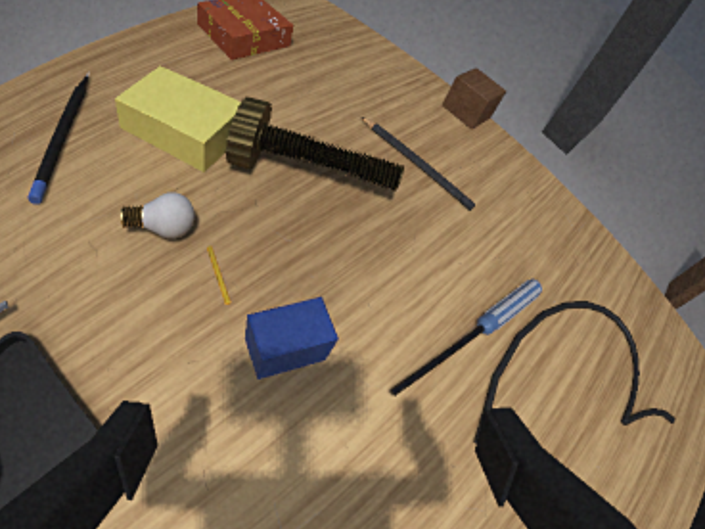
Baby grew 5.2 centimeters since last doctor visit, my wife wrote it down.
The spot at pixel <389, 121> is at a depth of 37.6 centimeters.
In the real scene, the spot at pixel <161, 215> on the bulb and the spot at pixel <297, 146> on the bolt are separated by 10.1 centimeters, point to point.
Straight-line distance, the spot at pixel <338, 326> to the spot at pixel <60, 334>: 16.3 centimeters.
